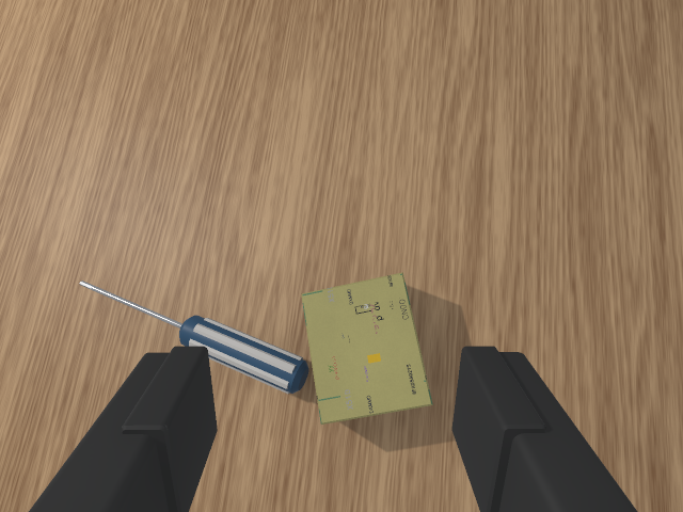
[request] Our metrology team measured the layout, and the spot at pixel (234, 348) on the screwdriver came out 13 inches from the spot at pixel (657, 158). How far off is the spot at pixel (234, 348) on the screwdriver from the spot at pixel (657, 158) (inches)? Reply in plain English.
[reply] It comes to 13 inches.
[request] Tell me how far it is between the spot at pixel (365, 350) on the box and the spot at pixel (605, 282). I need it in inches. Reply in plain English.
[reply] 6.8 inches
